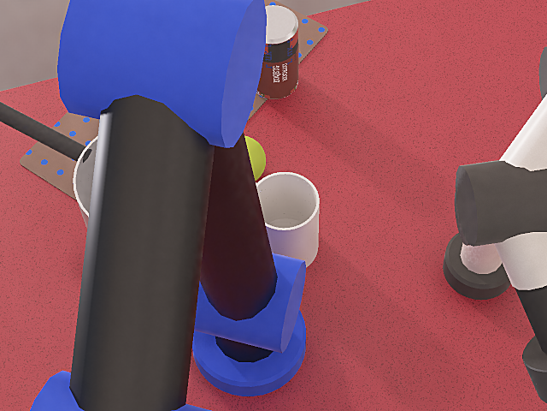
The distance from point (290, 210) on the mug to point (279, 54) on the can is 0.206 metres.
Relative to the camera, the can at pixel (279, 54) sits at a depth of 1.494 metres.
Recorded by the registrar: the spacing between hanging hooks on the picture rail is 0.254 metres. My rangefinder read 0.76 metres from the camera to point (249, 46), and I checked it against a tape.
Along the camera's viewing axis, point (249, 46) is 0.76 metres out.
